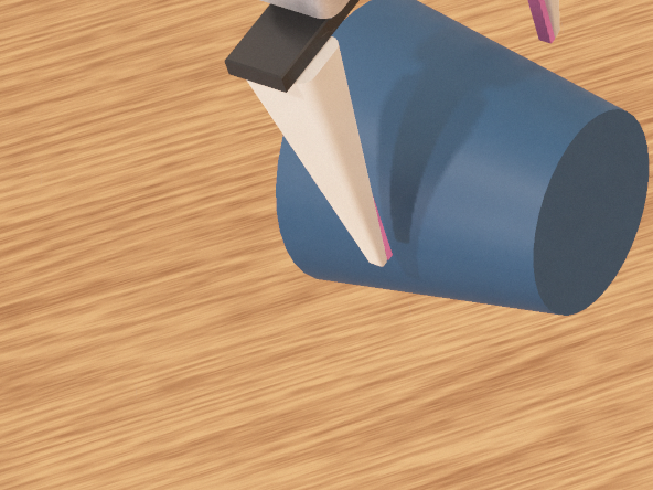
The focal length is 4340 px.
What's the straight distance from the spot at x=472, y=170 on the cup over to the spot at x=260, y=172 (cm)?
124.4 centimetres
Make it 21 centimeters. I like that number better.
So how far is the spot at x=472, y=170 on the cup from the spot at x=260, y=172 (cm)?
124.4 centimetres
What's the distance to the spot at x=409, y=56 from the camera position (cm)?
118.9 centimetres
